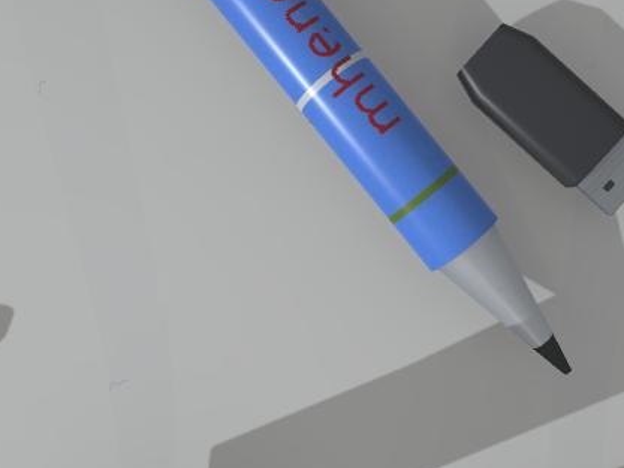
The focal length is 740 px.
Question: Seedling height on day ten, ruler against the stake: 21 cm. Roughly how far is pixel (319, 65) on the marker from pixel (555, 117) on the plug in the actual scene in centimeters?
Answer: 4.5 cm

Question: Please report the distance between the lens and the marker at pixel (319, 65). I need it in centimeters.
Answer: 13 cm

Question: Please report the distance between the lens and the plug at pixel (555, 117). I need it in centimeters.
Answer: 13.3 cm

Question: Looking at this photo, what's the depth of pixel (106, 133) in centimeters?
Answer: 15.2 cm

